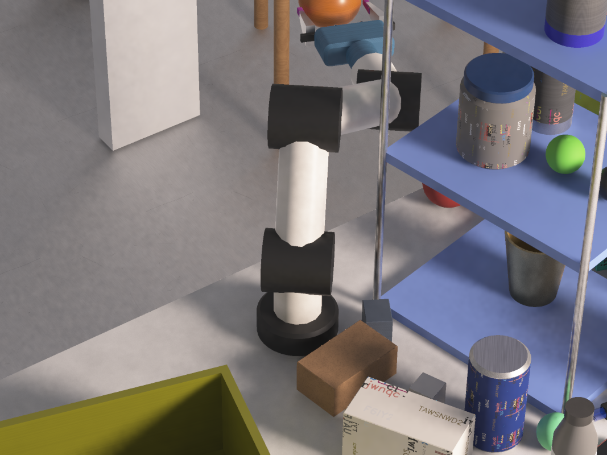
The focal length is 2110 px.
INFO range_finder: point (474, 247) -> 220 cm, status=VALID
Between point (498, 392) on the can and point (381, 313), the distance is 20 cm.
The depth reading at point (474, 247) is 220 cm.
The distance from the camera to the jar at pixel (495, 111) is 194 cm.
